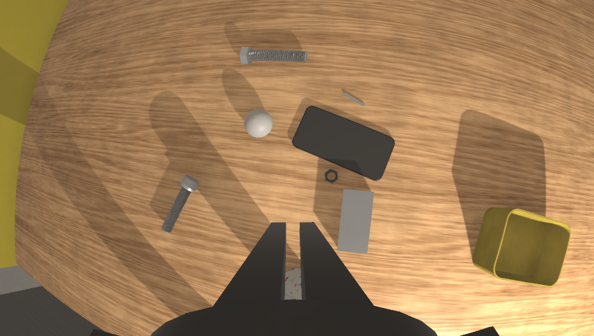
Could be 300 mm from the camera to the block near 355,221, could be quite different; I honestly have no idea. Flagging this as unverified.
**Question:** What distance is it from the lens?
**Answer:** Roughly 389 mm.

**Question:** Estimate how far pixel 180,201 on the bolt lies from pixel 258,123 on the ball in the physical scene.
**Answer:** Roughly 193 mm.

